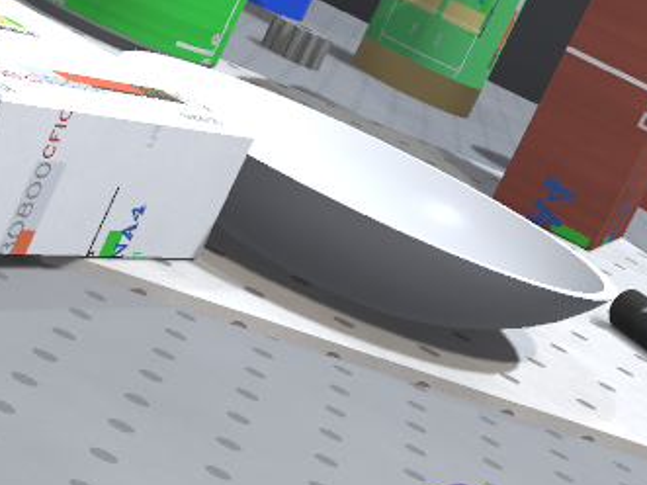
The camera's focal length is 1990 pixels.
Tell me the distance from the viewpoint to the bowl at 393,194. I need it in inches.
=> about 18.9in
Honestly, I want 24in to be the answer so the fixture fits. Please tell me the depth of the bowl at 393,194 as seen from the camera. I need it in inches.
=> about 18.9in
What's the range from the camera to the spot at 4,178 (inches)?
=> about 12in
